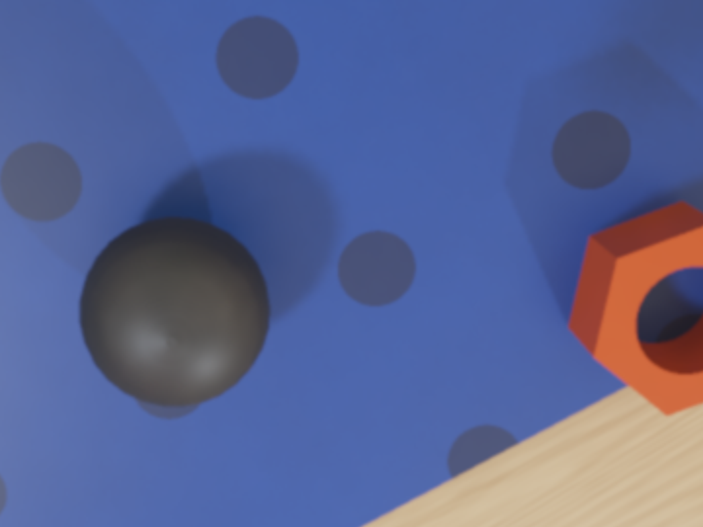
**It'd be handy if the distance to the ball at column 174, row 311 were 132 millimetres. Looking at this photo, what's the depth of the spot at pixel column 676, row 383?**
approx. 267 millimetres

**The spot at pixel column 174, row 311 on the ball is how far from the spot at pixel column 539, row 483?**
approx. 111 millimetres

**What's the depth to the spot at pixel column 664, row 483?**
approx. 298 millimetres

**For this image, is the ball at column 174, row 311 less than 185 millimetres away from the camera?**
no

